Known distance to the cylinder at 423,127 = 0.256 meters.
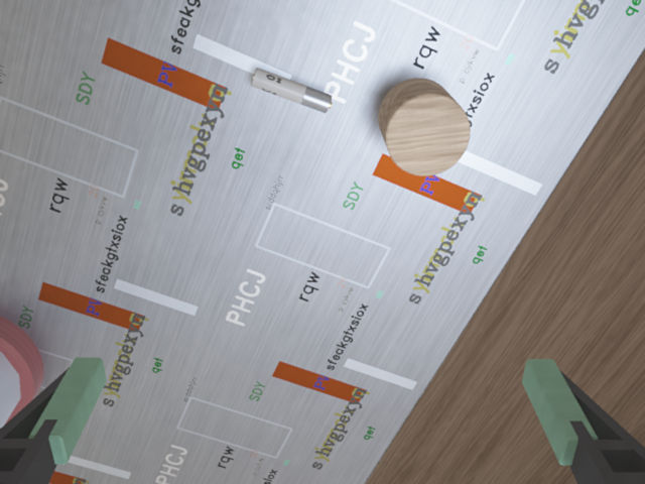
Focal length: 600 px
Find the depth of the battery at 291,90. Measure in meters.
~0.273 meters.

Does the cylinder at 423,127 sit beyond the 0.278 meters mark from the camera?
No.

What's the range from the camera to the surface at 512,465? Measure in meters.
~1.485 meters.

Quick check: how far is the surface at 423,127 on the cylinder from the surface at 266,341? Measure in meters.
~0.157 meters.

